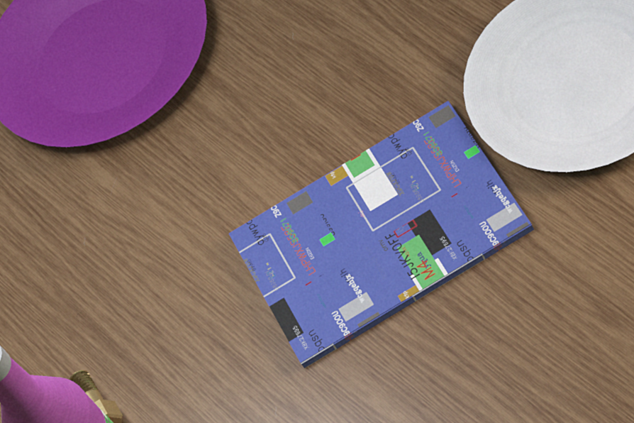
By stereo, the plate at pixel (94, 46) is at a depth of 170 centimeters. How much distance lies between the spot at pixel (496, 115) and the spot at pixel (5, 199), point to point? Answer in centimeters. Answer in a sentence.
Measured in 3D, the distance from the spot at pixel (496, 115) to the spot at pixel (5, 199) is 39 cm.

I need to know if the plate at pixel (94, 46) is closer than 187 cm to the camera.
Yes

